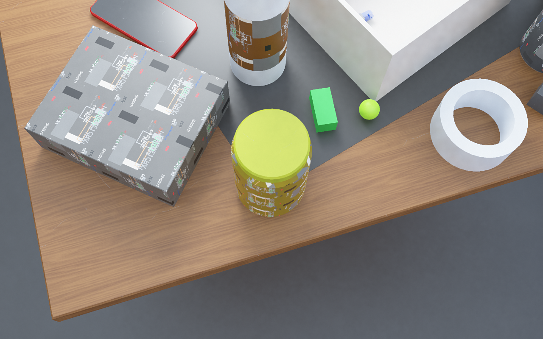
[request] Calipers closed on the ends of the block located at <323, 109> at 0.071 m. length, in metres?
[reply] 0.071 m
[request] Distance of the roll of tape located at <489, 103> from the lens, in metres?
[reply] 0.98 m
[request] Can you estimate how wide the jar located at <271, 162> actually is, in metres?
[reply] 0.107 m
